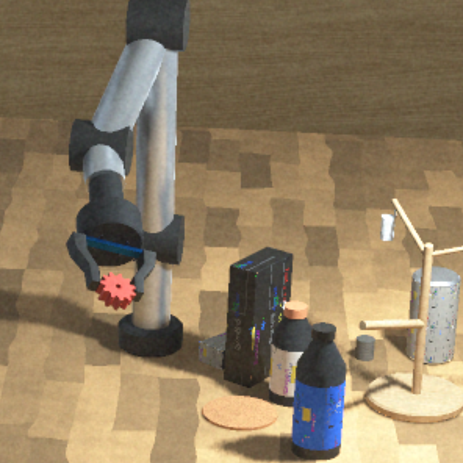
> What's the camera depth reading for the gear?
2.88 m.
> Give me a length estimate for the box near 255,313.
0.18 m.
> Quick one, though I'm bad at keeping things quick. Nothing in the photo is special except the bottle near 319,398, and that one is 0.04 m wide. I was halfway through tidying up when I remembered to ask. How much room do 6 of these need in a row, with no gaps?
0.24 m.
